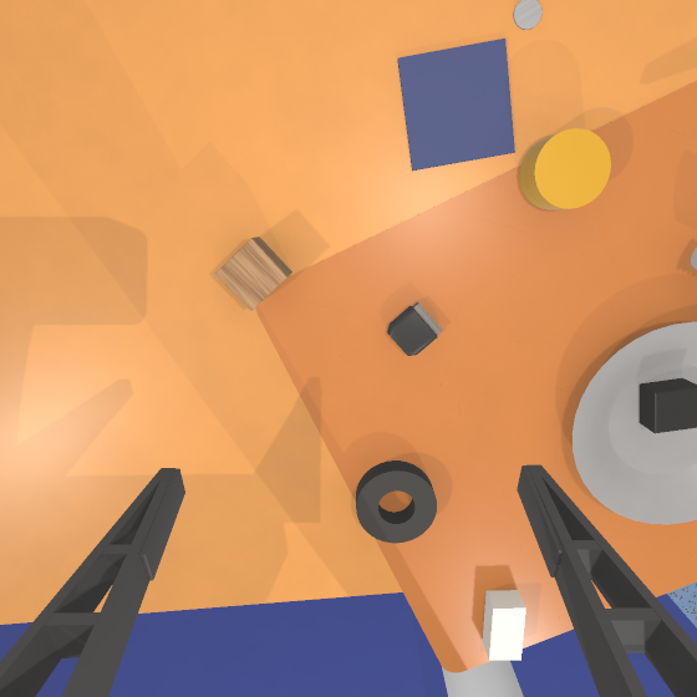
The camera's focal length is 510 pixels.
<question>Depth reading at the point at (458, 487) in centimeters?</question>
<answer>Measured from the camera, the point at (458, 487) is 45.6 cm away.</answer>
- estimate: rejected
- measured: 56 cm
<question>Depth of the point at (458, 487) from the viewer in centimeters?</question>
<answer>In camera coordinates, the point at (458, 487) has a depth of 56 cm.</answer>
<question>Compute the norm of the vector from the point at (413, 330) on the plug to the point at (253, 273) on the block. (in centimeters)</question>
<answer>The direct distance between the point at (413, 330) on the plug and the point at (253, 273) on the block works out to 16.4 cm.</answer>
